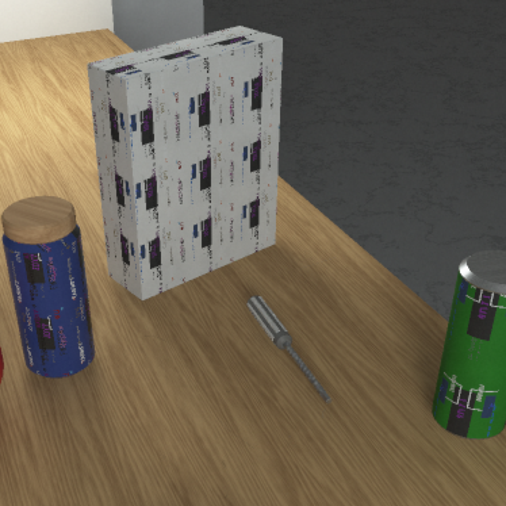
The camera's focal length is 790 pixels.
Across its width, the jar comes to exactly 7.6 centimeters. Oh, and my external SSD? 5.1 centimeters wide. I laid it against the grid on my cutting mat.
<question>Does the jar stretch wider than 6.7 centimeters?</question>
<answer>Yes.</answer>
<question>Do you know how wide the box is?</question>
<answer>24.3 centimeters wide.</answer>
